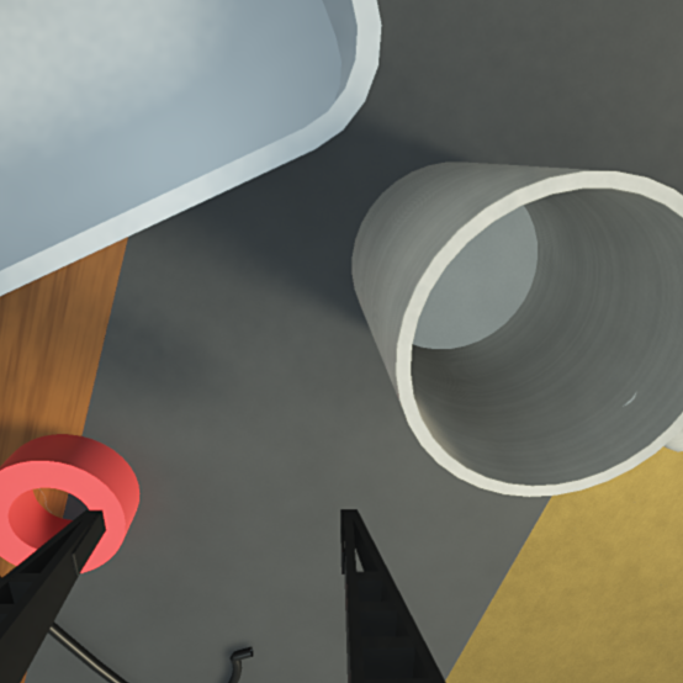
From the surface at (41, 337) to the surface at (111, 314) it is 0.028 metres.
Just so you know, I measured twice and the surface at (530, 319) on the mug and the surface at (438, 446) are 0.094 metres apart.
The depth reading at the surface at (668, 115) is 0.179 metres.
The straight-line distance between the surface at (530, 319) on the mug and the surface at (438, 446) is 0.094 metres.
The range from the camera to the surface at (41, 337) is 0.189 metres.
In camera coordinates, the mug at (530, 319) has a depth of 0.186 metres.
